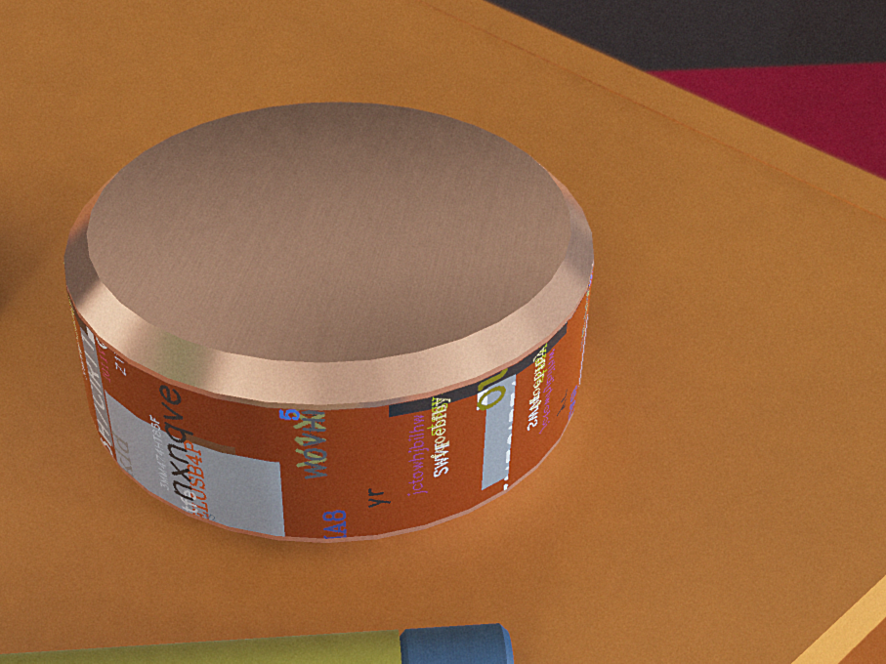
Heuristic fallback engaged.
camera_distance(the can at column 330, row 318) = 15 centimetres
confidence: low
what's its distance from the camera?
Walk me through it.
Physical size ≈ 7.7 cm
Opposite edges: (76, 340), (588, 302)
Size in pixels = √((588 - 76)² + (340 - 302)²) = 513 px
Focal length ≈ 1210 px
Depth = focal length × physical size / size in pixels = 1210 × 7.7 / 513 = 18.2 cm
